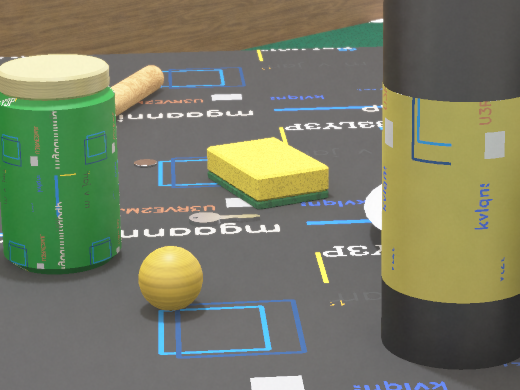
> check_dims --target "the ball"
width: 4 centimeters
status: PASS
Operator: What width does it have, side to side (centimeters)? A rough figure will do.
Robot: 4 centimeters
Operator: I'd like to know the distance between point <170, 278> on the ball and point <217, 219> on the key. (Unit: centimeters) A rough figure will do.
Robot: 19 centimeters
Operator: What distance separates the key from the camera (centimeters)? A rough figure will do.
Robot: 115 centimeters
